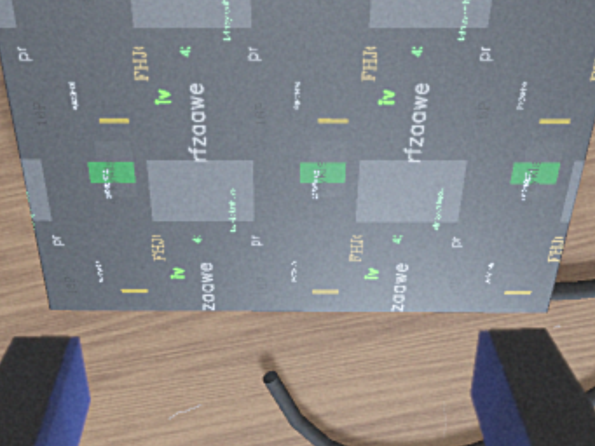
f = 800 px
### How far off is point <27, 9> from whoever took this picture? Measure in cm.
About 19.8 cm

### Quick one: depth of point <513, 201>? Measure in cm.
About 23.5 cm

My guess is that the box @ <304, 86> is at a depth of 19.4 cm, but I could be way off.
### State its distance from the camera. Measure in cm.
About 21.2 cm

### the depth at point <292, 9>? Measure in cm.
About 20 cm

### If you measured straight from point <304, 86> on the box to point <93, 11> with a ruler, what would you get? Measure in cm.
About 5.8 cm

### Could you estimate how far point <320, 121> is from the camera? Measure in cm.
About 21.8 cm

